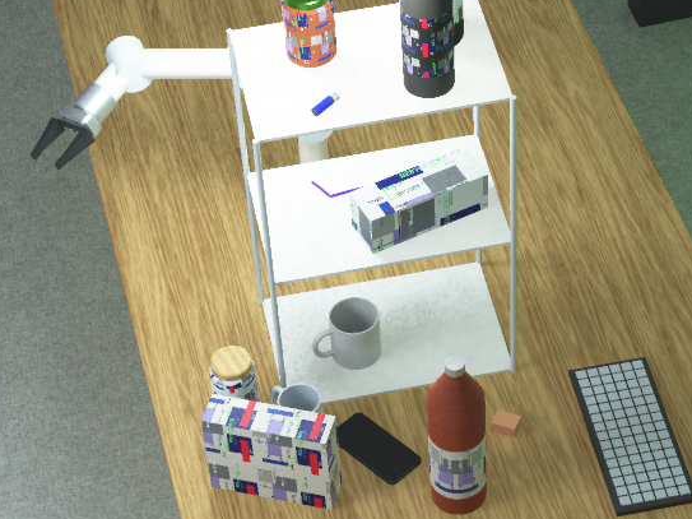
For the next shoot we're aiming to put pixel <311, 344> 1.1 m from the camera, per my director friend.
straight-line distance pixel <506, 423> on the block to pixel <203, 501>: 0.5 m
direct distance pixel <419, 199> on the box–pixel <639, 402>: 0.5 m
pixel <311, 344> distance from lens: 3.8 m
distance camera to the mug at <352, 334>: 3.7 m
